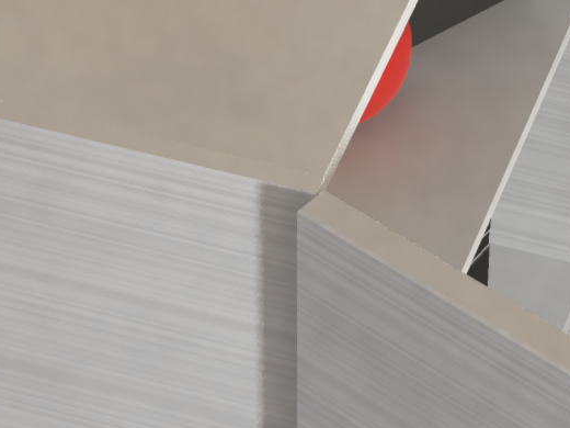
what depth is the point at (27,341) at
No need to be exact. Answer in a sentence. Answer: The camera is 1.4 m from the point at (27,341).
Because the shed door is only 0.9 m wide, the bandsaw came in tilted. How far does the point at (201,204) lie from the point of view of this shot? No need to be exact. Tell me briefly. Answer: Maybe 1.3 m.
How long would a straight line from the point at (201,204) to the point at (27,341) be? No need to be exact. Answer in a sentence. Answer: My estimate is 0.1 m.
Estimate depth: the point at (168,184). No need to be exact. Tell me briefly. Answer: About 1.3 m from the camera.
